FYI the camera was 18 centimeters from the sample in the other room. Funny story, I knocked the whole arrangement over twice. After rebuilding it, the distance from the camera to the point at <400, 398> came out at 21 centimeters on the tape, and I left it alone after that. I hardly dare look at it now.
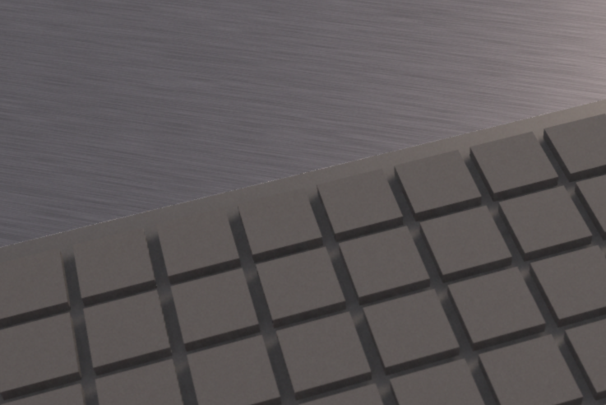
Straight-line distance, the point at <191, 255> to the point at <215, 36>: 10 centimeters.
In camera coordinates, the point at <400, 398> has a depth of 21 centimeters.
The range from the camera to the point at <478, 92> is 29 centimeters.
